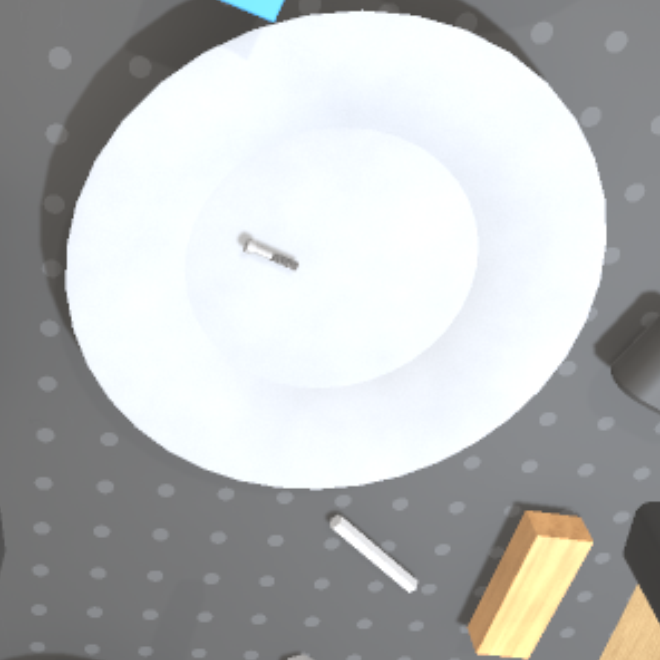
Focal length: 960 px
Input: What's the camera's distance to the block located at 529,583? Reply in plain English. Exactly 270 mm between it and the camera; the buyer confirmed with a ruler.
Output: The range from the camera to the block located at 529,583 is 270 mm.
